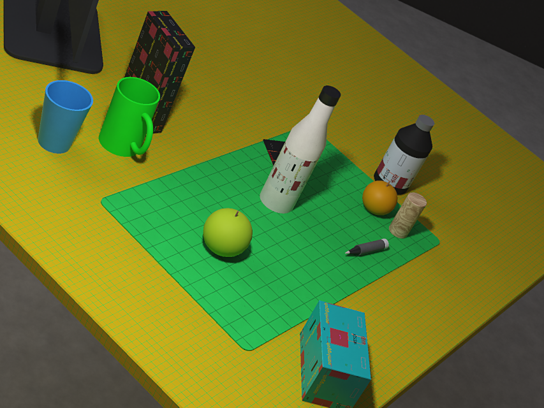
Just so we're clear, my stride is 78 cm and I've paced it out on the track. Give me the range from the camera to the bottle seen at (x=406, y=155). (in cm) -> 188 cm
